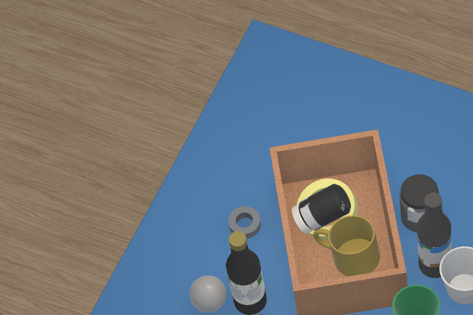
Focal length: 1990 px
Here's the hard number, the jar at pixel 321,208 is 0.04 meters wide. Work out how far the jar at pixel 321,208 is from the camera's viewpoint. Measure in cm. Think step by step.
True span = 4.0 cm, as given
Endpoints: (313, 194), (328, 223)
Span in the image = √((328 - 313)² + (223 - 194)²) = 33 px
Distance = focal length × true span / span in the image = 1990 × 4.0 / 33 = 241.2 cm
